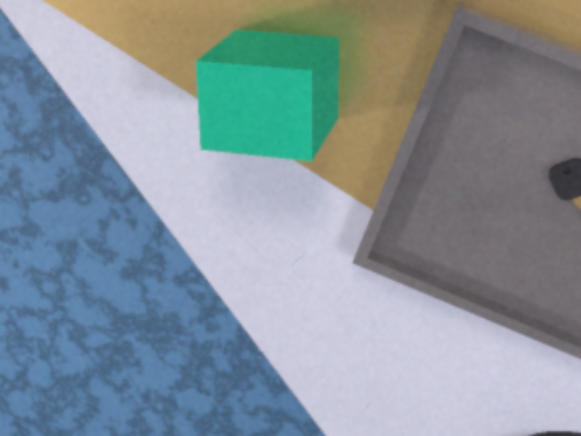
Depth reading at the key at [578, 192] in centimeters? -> about 40 centimeters
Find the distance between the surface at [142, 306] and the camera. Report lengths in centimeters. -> about 146.7 centimeters
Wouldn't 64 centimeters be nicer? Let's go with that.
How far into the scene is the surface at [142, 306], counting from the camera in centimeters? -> about 146.7 centimeters
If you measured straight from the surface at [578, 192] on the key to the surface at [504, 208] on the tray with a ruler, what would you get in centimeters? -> about 3.7 centimeters
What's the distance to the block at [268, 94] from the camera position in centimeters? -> about 36.9 centimeters
